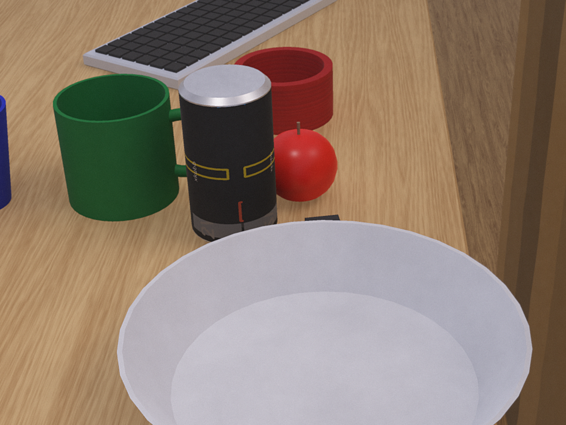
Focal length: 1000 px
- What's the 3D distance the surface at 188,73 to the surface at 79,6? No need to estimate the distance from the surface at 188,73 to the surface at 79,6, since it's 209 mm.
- 209 mm.
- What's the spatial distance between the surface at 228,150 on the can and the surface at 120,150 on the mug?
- About 72 mm.
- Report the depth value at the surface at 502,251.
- About 1395 mm.
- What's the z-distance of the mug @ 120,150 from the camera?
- About 539 mm.
